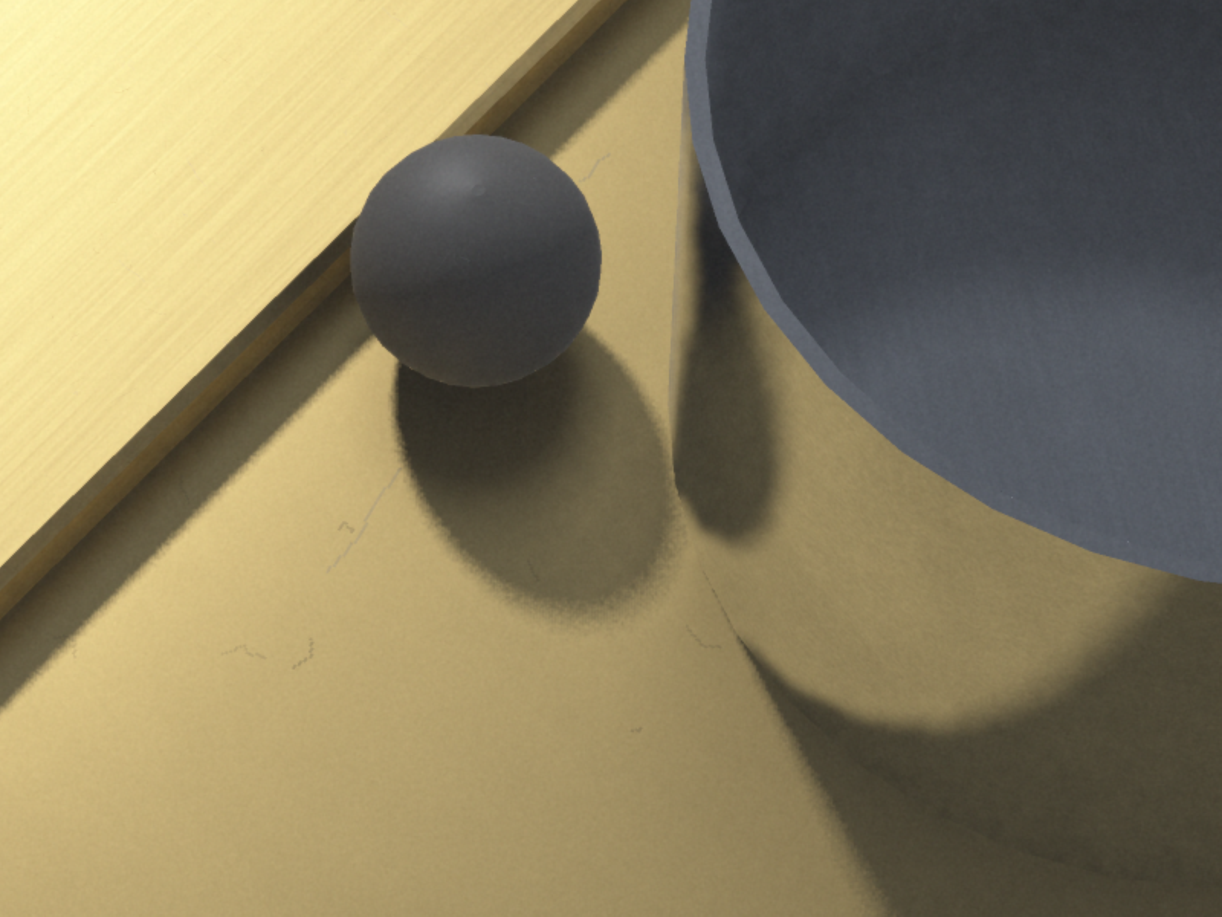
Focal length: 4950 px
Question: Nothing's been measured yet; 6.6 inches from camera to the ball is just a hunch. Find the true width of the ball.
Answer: 1.5 inches.

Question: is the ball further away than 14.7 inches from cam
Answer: Yes.

